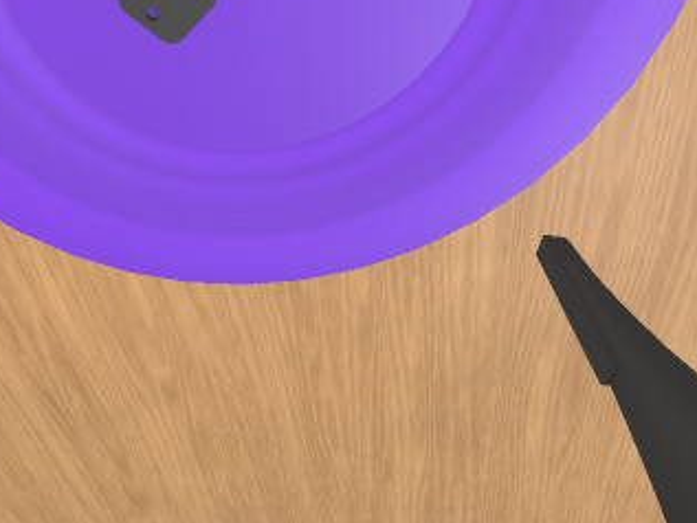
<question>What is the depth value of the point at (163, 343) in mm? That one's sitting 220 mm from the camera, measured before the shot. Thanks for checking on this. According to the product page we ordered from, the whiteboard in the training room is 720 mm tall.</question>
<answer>220 mm</answer>
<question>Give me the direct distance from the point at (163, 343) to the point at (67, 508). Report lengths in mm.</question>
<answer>115 mm</answer>
